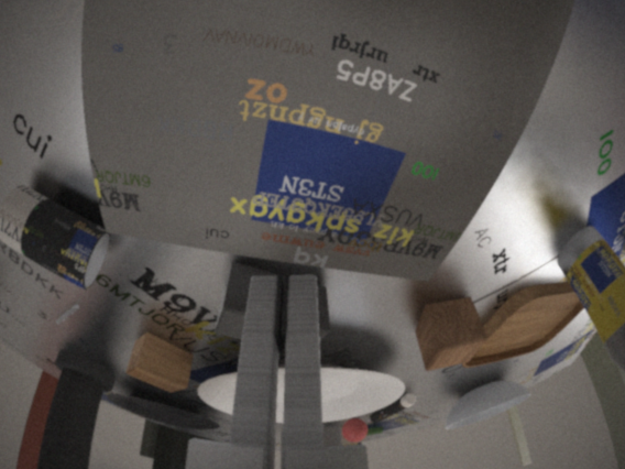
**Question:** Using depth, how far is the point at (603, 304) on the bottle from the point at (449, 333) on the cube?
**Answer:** I get 4.4 inches.

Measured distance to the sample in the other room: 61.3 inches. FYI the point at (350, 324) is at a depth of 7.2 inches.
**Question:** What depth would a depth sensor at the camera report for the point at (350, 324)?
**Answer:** That's 7.2 inches.

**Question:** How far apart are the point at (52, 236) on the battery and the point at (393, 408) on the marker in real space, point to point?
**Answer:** I get 16.1 inches.

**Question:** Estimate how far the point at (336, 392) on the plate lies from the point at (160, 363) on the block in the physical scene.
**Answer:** 7.4 inches

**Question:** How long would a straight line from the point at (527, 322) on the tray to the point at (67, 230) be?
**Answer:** It comes to 13.9 inches.

